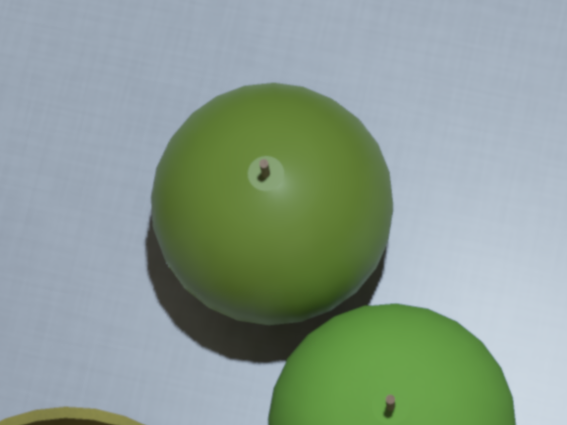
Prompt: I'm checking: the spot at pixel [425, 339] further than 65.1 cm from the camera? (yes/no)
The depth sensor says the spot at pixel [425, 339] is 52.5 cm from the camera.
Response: No

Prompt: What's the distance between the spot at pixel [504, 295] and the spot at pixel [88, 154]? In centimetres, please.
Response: 10.2

